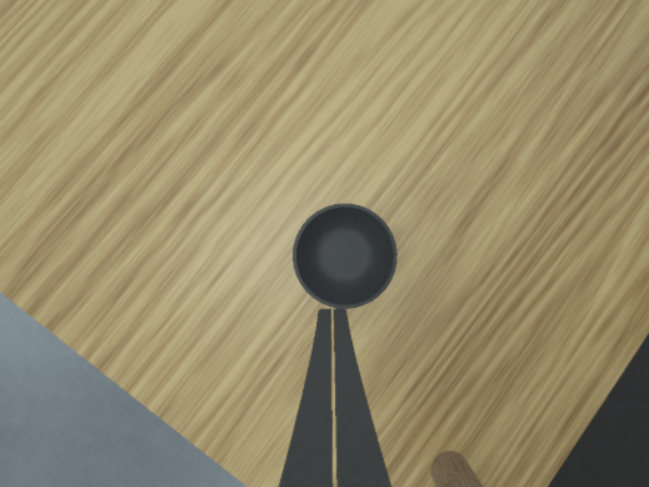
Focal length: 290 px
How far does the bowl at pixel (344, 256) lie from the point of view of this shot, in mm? About 256 mm.
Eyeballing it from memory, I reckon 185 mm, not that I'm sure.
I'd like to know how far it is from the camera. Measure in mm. About 256 mm.
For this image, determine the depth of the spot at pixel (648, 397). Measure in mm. About 437 mm.
